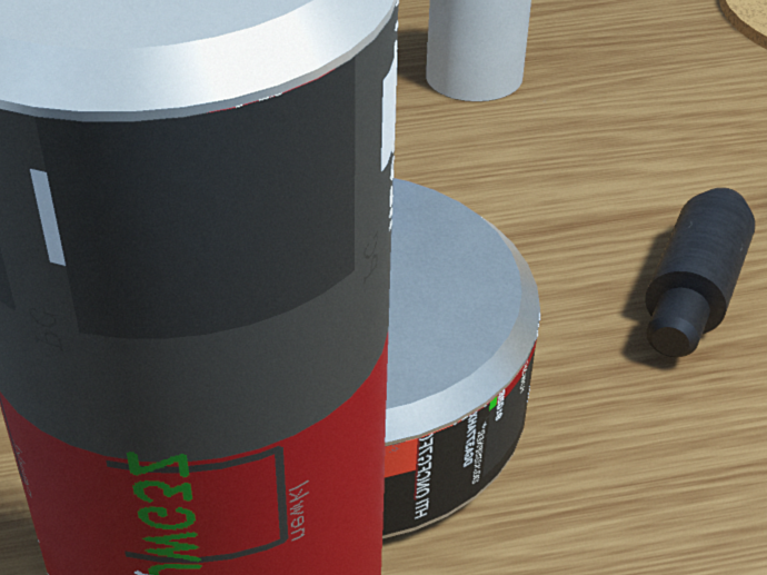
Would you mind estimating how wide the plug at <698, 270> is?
around 1.7 cm
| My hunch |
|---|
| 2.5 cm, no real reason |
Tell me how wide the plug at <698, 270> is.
around 1.7 cm
